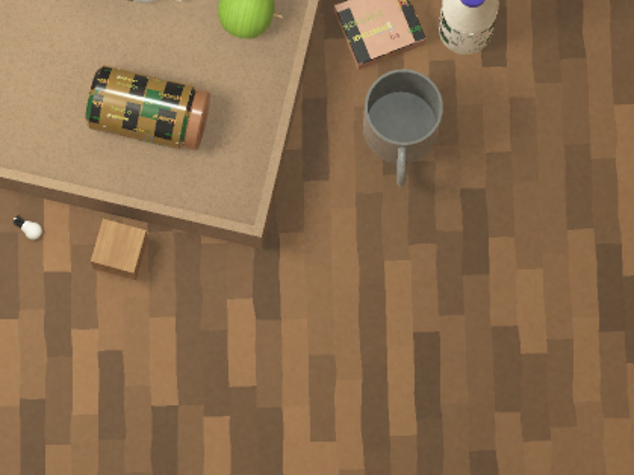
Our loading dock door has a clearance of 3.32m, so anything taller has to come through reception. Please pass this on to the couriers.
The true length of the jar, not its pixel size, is 0.13m.
